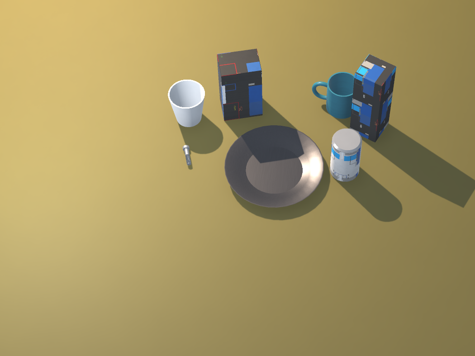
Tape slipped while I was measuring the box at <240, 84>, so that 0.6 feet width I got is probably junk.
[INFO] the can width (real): 0.2 feet.
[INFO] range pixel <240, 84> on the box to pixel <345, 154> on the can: 1 foot.
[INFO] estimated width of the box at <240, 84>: 0.3 feet.
